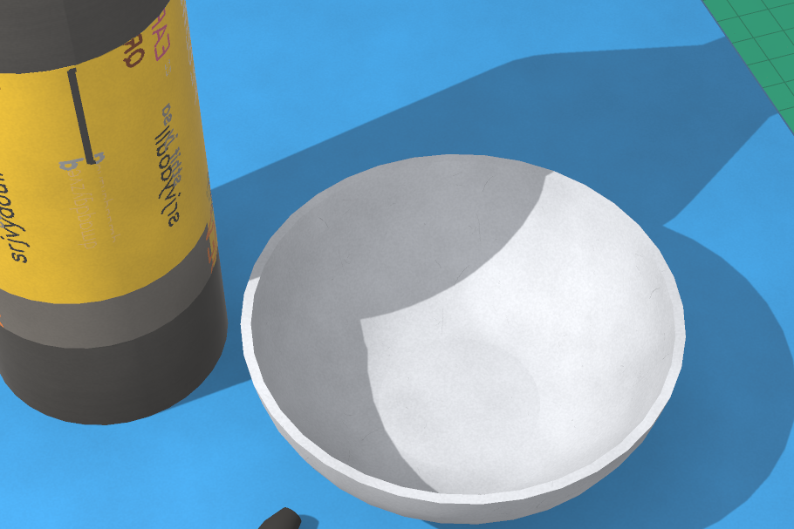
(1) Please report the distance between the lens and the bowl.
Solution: 54.3 cm.
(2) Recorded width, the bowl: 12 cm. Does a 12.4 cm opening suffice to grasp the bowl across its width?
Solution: Yep.
